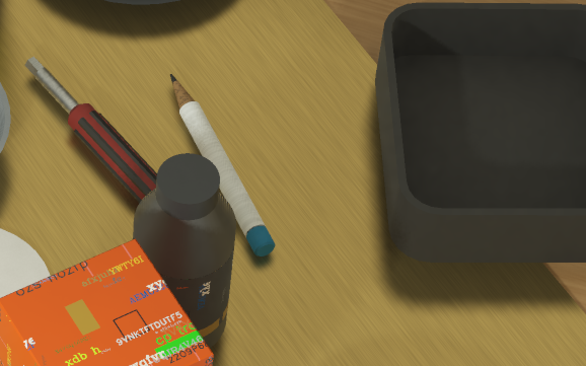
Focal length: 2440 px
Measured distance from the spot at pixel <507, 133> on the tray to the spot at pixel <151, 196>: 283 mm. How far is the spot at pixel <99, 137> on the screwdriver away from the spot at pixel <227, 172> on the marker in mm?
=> Around 81 mm.
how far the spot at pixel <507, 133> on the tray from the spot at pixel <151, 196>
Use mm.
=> 283 mm.
